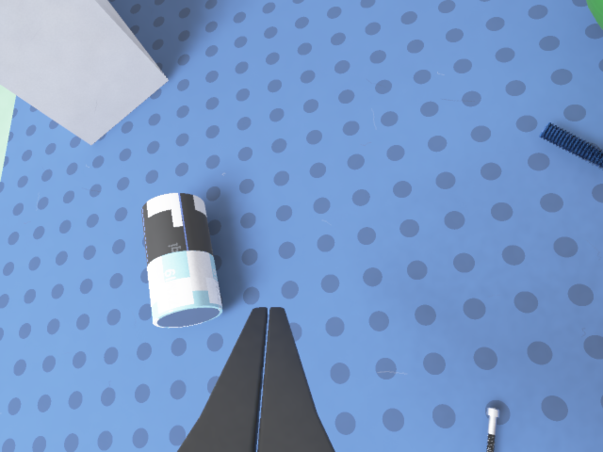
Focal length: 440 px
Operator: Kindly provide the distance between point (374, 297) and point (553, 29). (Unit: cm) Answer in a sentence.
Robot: It comes to 16.3 cm.
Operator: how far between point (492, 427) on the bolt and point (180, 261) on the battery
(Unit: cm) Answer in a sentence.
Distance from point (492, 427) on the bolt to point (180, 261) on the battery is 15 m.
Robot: 15 m can't be right. It looks like about 15 cm.
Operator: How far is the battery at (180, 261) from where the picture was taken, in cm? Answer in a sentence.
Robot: The camera is 20.9 cm from the battery at (180, 261).
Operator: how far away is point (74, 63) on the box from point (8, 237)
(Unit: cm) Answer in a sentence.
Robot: My estimate is 12.7 cm.
